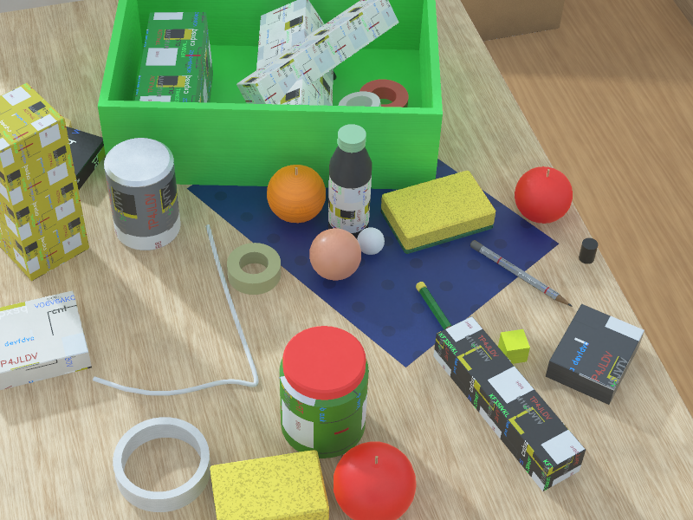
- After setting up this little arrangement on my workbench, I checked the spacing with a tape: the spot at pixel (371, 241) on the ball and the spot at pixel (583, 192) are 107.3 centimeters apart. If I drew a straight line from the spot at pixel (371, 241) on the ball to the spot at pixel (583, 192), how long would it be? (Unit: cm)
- 107.3 centimeters
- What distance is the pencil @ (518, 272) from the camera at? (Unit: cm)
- Around 101.9 centimeters
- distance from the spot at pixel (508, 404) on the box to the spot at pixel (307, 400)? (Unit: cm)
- Around 15.2 centimeters
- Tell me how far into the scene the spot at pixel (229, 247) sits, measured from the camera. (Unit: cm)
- Around 103.7 centimeters
